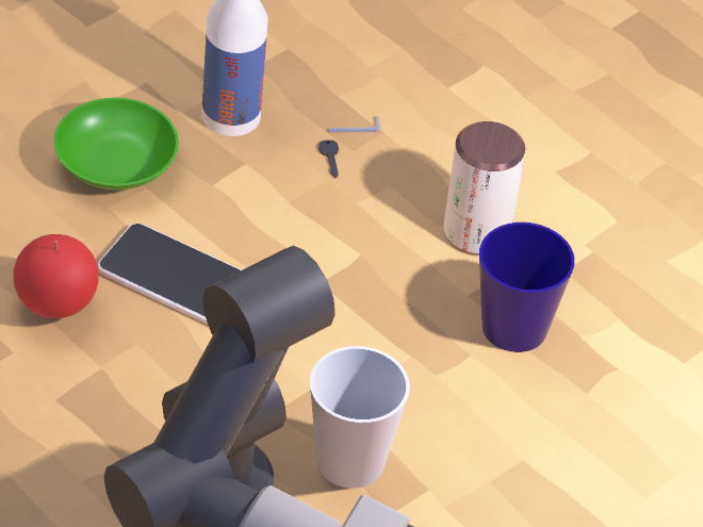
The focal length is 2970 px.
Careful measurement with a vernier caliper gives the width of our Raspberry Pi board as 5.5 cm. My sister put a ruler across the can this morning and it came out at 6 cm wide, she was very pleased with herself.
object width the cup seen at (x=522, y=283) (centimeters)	7
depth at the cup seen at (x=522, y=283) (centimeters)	257
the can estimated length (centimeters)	12
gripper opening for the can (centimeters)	6
